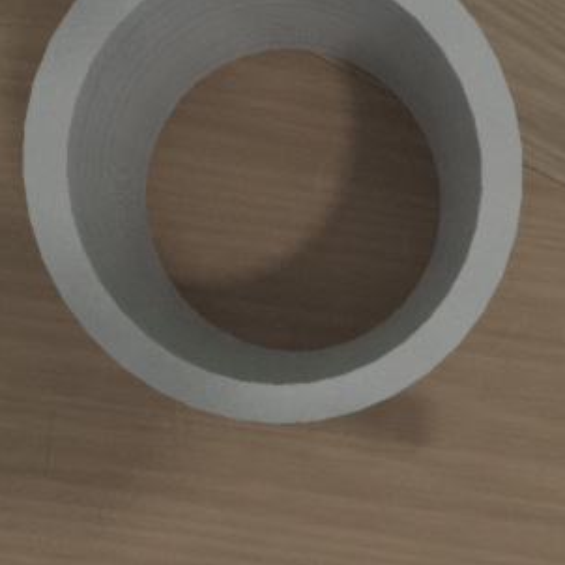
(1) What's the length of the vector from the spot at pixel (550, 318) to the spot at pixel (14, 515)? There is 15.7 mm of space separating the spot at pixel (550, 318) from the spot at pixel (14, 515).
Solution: That 15.7 mm doesn't fit this picture. I'd estimate 15.7 cm.
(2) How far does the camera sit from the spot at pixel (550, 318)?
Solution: About 16.6 cm.
